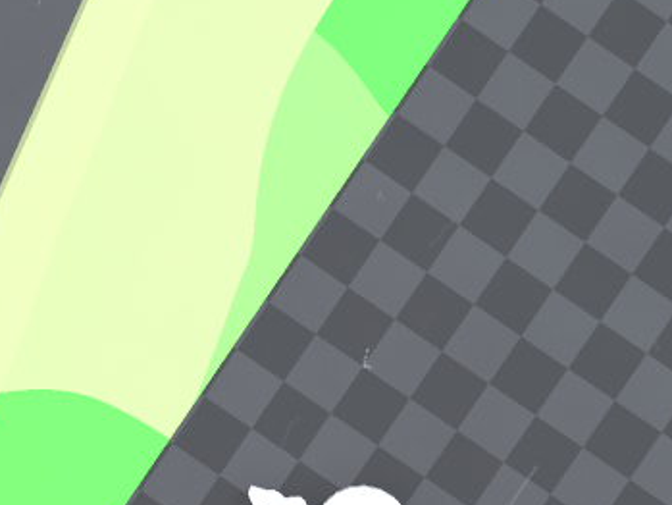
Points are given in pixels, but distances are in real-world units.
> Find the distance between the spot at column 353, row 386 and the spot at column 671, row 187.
10.6 centimeters
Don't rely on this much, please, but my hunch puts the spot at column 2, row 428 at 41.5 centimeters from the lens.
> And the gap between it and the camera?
38.9 centimeters
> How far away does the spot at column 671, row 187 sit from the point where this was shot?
39.5 centimeters
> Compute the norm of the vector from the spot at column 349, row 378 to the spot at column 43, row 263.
9.3 centimeters
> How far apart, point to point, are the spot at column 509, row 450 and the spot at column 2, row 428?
14.4 centimeters
